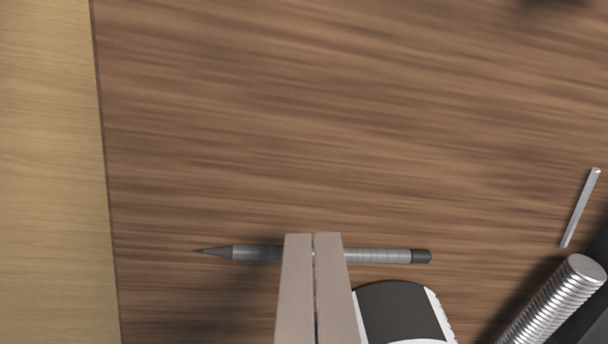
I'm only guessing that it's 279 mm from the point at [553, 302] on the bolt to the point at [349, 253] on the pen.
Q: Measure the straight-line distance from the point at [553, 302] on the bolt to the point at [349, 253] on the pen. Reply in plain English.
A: Approximately 125 mm.
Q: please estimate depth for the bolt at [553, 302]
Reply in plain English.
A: Its depth is about 214 mm.
